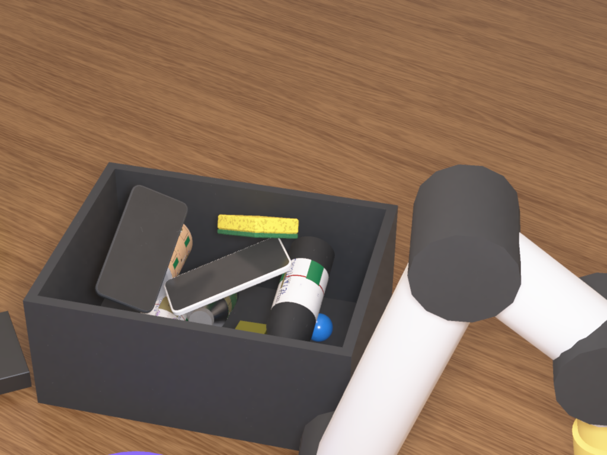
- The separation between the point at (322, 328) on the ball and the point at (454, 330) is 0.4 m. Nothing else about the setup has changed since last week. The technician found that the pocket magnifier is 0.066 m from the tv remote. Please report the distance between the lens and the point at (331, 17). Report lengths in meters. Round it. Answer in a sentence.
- The camera is 2 m from the point at (331, 17).
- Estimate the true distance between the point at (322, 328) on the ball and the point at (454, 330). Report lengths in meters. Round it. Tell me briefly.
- Straight line: 0.4 m.
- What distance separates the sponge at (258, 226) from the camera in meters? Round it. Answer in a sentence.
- The depth is 1.4 m.
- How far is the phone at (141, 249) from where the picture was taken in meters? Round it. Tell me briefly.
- 1.4 m.
